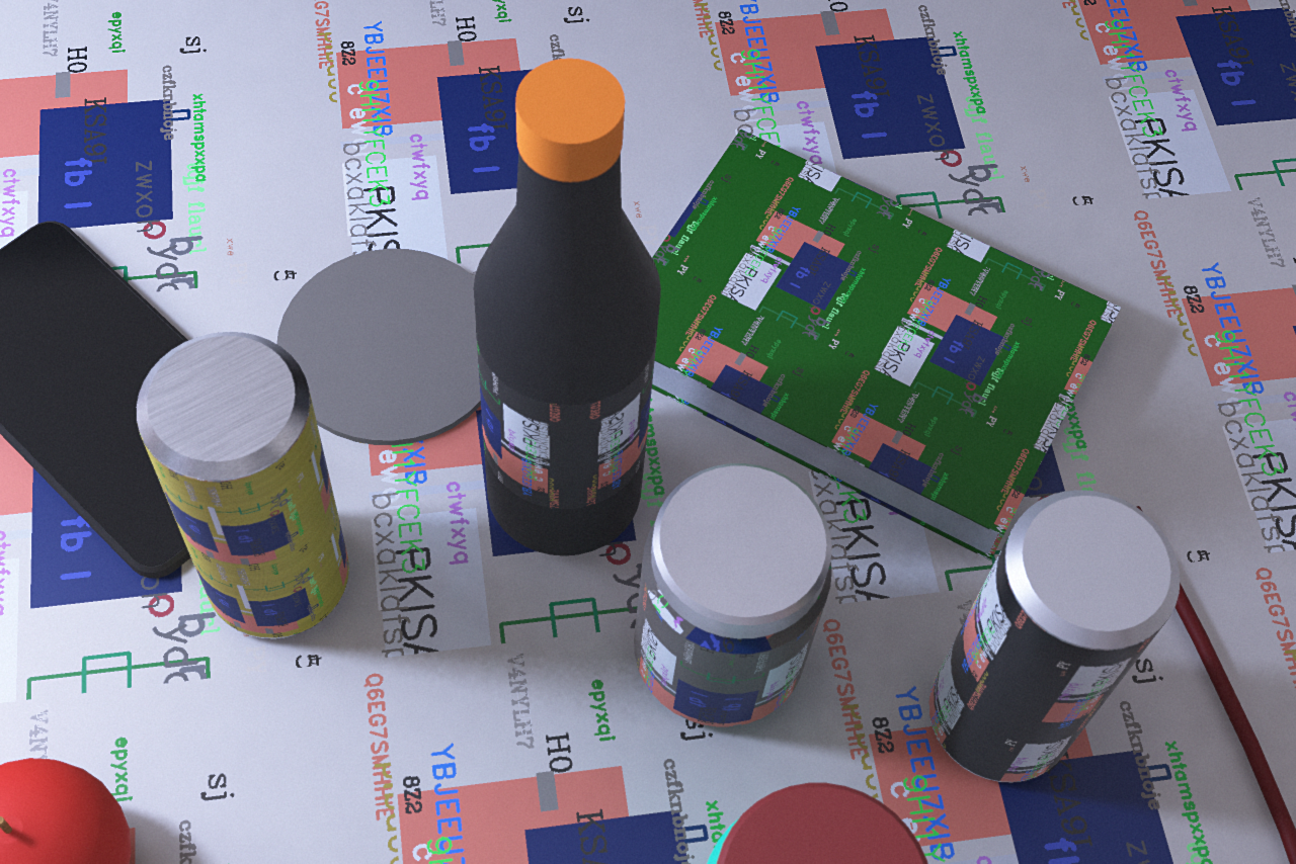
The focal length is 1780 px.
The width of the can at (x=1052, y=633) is 5.2 cm.
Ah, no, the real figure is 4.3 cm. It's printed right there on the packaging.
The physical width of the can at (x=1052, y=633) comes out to 4.3 cm.
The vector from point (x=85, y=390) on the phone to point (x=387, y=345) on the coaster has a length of 9.8 cm.
